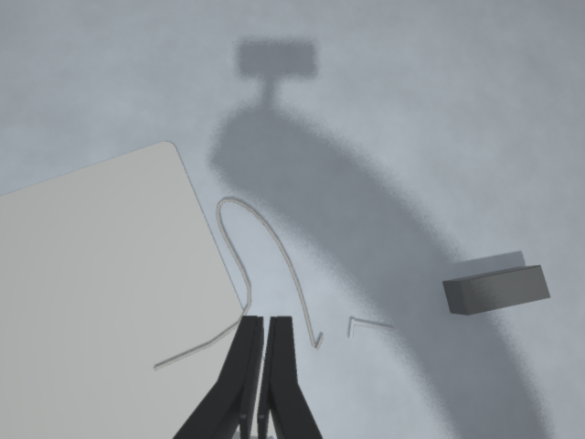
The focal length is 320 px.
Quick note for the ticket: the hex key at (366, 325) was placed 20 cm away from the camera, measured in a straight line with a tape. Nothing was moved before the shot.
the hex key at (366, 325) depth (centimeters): 20
